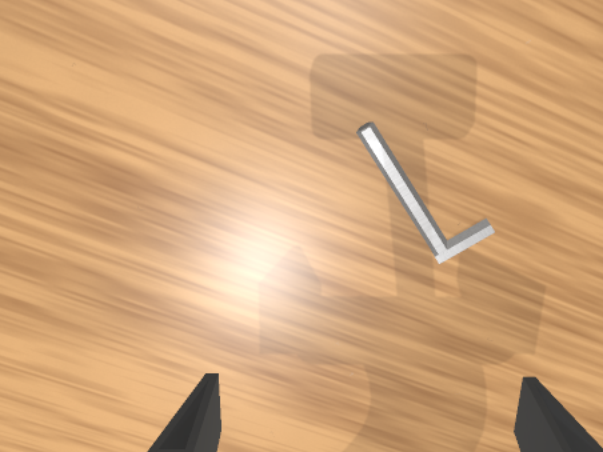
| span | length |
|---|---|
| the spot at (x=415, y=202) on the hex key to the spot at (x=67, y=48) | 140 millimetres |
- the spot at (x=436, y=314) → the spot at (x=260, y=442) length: 103 millimetres
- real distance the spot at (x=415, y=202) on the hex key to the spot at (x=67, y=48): 140 millimetres
